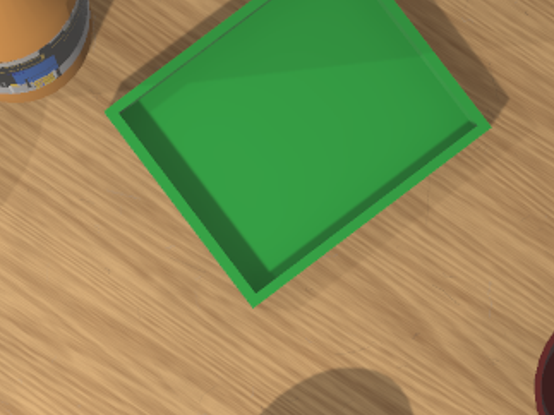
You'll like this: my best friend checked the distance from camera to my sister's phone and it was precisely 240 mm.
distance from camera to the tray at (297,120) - 1080 mm
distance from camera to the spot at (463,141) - 1073 mm
